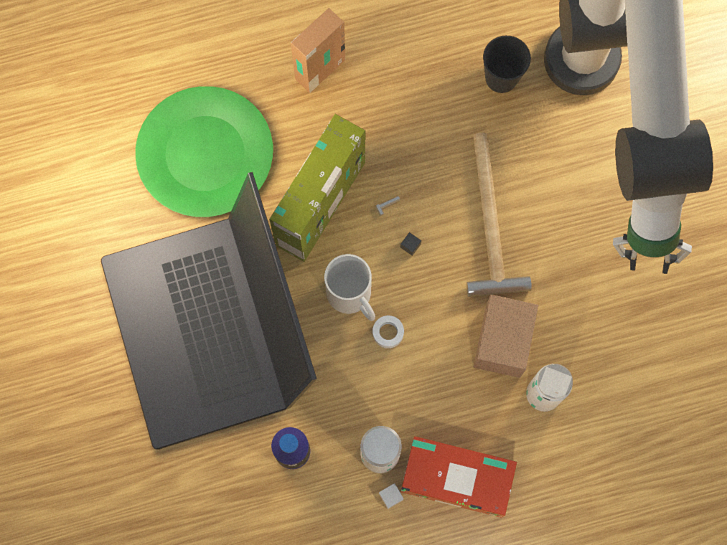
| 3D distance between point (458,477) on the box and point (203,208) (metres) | 0.65 |
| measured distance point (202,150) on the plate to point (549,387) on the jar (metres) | 0.75 |
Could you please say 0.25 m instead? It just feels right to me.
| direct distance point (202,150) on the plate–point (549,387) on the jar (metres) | 0.75 |
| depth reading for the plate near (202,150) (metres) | 2.41 |
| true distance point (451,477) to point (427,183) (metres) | 0.53 |
